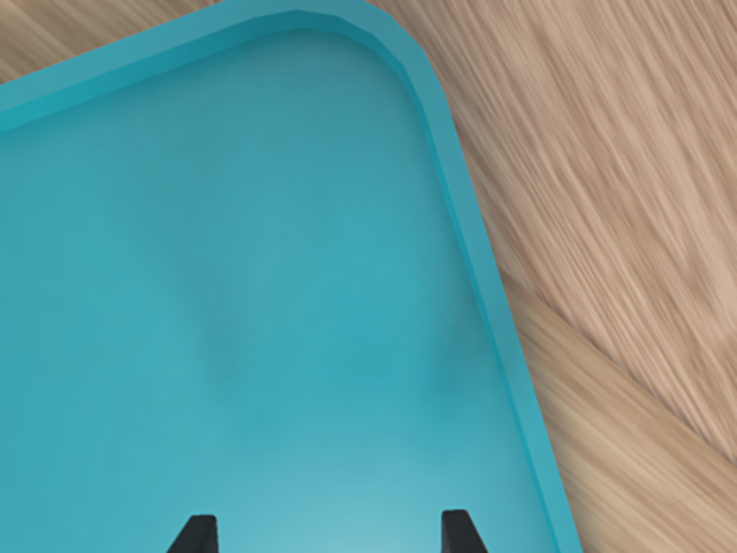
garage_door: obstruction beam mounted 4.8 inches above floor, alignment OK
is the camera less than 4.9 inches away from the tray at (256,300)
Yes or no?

No

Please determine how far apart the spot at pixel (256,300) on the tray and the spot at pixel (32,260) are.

Looks like 2.8 inches.

